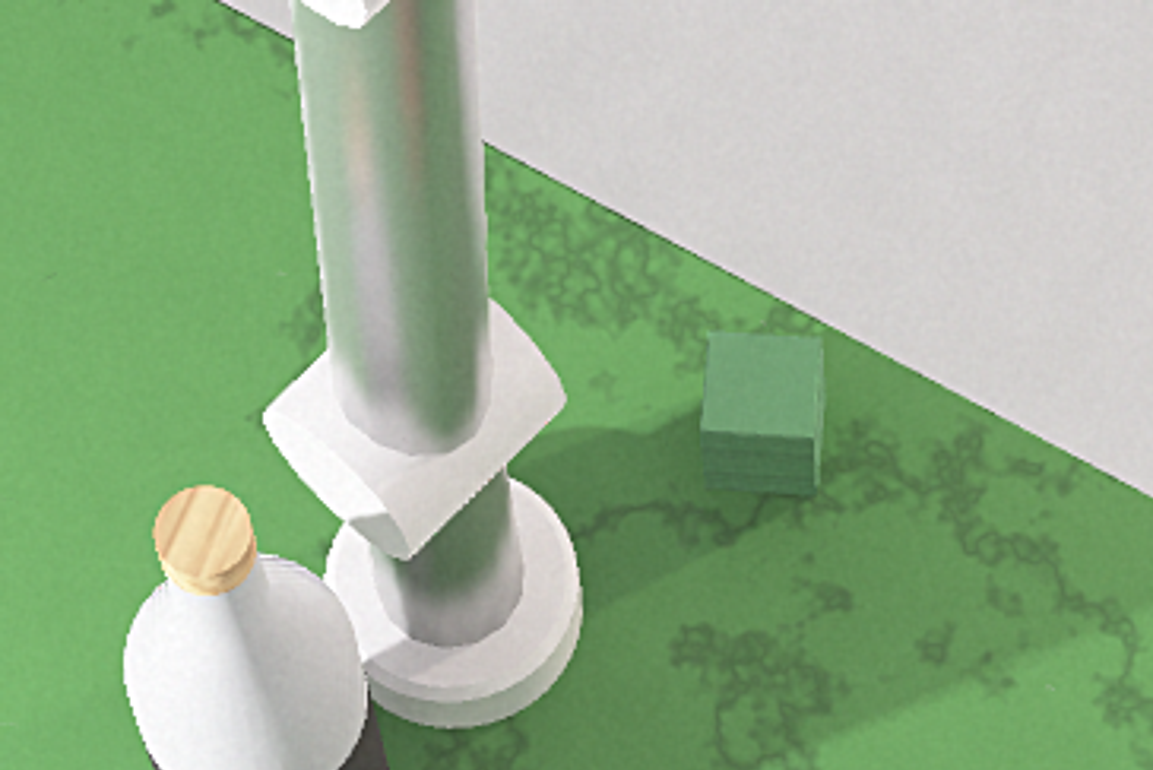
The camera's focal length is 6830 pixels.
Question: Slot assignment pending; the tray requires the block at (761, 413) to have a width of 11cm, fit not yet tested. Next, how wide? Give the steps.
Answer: Distance ≈ 239.0 cm
Edges: (701, 409), (821, 417)
Size in the image = √((821 − 701)² + (417 − 409)²) = 120 px
Real size = distance × size in the image ÷ focal length = 239.0 × 120 ÷ 6830 = 4.2 cm
